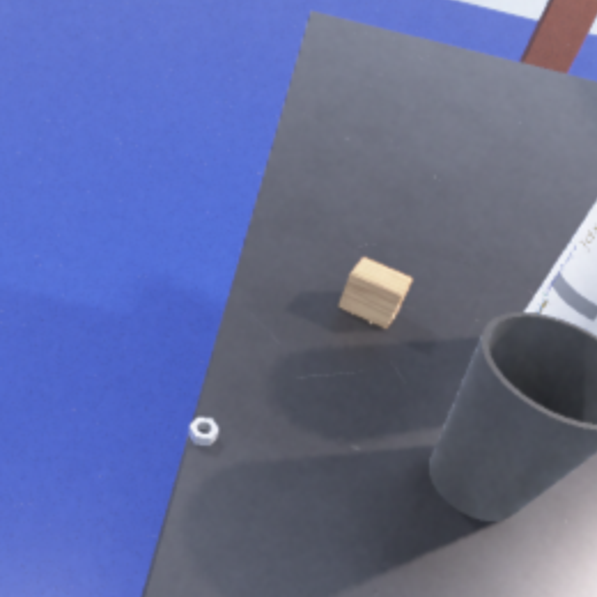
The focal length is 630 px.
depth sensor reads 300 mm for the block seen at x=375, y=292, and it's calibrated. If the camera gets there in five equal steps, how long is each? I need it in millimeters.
60

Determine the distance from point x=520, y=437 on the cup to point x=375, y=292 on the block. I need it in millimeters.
117

